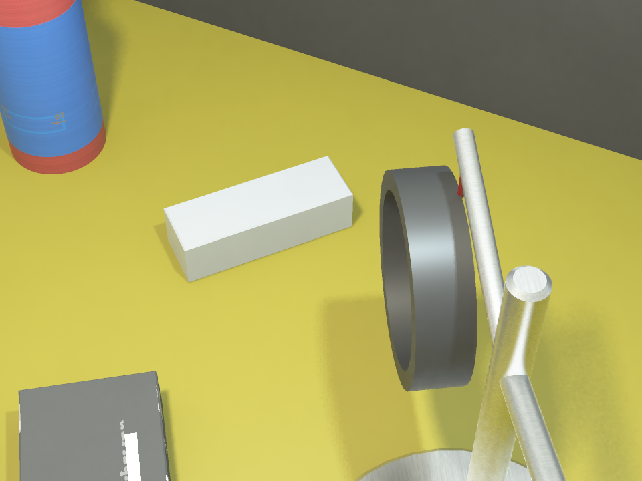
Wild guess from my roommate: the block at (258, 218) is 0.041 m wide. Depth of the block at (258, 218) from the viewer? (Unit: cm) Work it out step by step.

Actual size ≈ 4.3 cm
Endpoints: (248, 181), (272, 253)
Apparent size = √((272 - 248)² + (253 - 181)²) = 76 px
Focal length ≈ 1190 px
Depth = focal length · actual size / apparent size = 1190 · 4.3 / 76 = 67.3 cm
